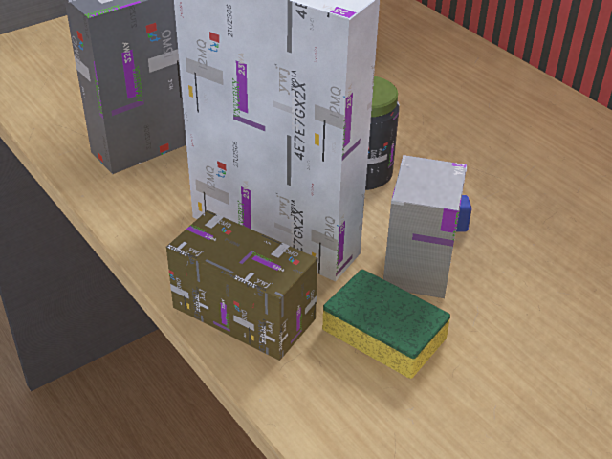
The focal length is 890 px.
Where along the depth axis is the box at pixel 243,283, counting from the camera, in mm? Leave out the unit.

818

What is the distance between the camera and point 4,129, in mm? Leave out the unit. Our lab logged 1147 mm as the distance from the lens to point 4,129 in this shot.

1147

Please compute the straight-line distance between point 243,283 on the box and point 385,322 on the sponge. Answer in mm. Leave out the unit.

143

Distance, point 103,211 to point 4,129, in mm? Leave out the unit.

228

